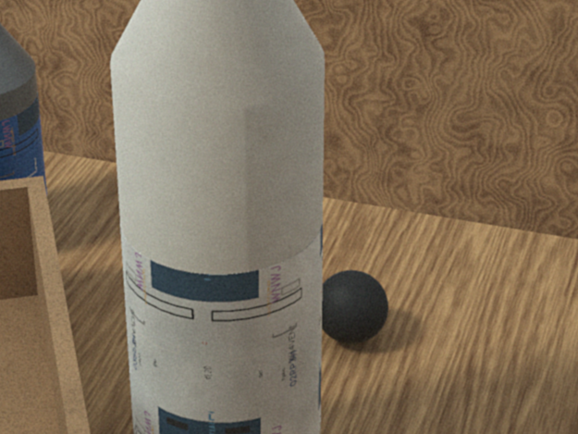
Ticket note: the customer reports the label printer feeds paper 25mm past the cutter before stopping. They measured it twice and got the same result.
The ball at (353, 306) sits 861mm from the camera.
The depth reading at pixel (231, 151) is 640mm.
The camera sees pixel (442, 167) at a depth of 1275mm.
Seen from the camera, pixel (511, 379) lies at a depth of 861mm.
